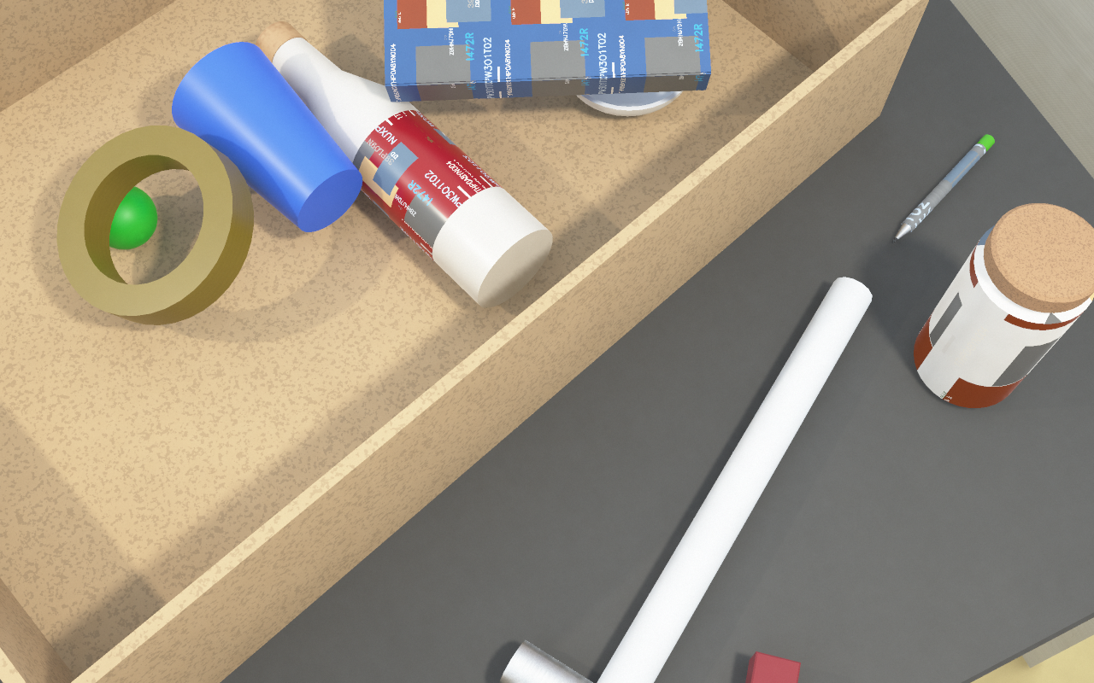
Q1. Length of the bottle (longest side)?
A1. approximately 23.6 centimeters

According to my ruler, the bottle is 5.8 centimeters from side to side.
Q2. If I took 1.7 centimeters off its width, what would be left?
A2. 4.1 centimeters

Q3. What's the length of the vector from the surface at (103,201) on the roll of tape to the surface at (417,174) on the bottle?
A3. approximately 18.2 centimeters

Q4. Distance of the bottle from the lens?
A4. approximately 70.6 centimeters

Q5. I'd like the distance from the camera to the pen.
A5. approximately 77 centimeters

